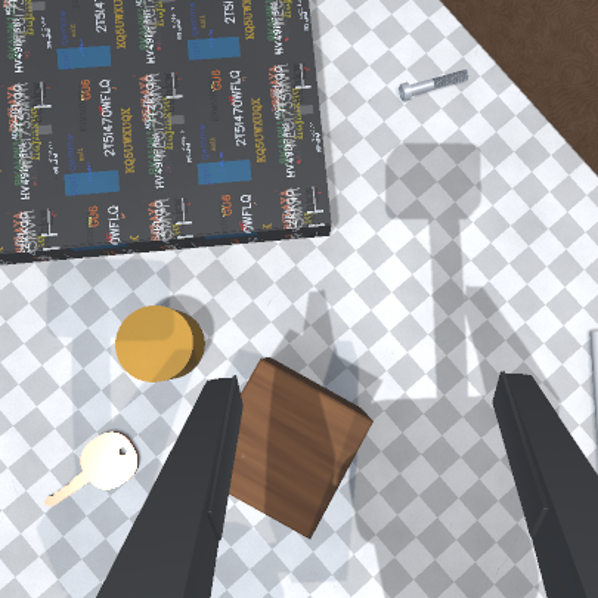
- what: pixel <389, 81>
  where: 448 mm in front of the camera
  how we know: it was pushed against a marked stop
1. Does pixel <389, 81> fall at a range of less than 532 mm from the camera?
yes
